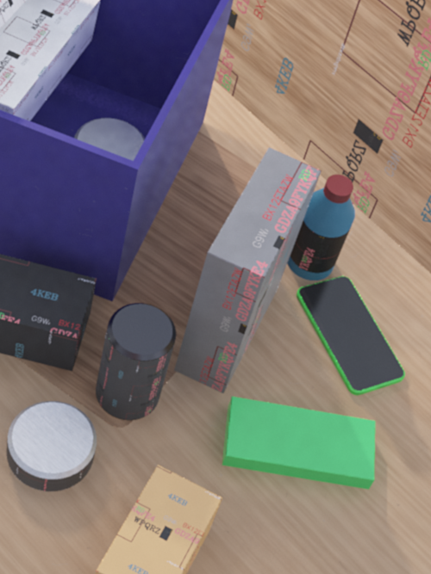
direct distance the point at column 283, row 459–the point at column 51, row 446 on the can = 23.1 centimeters.
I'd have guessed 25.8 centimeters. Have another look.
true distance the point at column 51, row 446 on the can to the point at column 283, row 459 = 23.1 centimeters.
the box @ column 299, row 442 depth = 126.2 centimeters.
